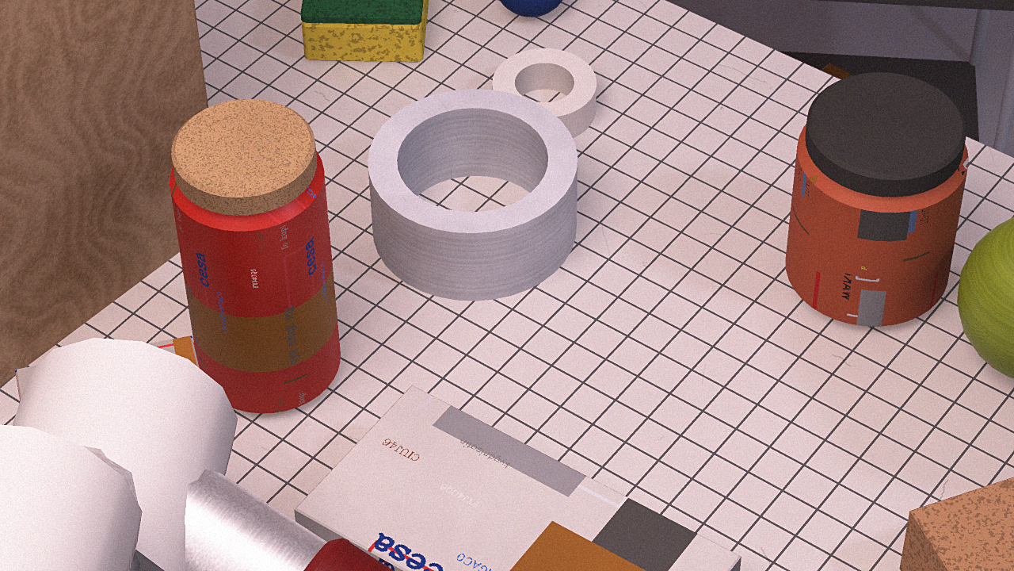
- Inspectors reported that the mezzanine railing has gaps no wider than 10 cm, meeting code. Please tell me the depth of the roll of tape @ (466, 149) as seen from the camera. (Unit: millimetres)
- about 1260 mm
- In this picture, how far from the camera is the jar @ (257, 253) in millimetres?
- about 1075 mm
